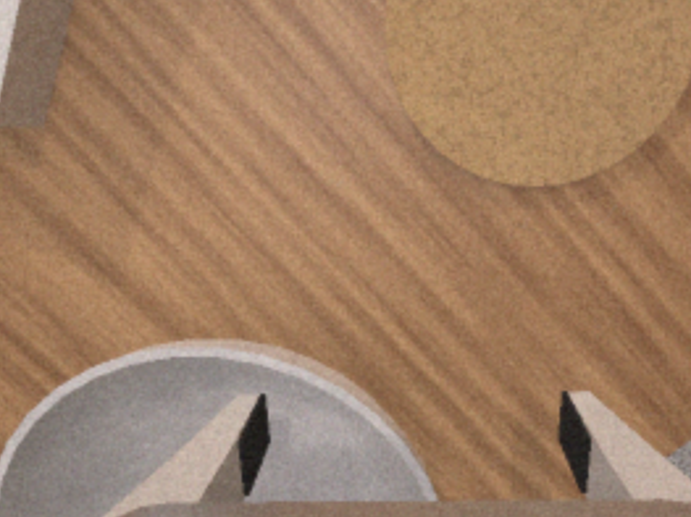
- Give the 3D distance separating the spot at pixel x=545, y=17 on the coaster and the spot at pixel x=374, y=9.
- approximately 55 mm
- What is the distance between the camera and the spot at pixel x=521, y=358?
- approximately 211 mm
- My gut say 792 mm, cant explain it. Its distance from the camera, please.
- approximately 211 mm
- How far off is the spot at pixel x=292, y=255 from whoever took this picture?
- approximately 213 mm
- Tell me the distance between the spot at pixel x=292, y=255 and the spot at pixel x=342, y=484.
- approximately 93 mm
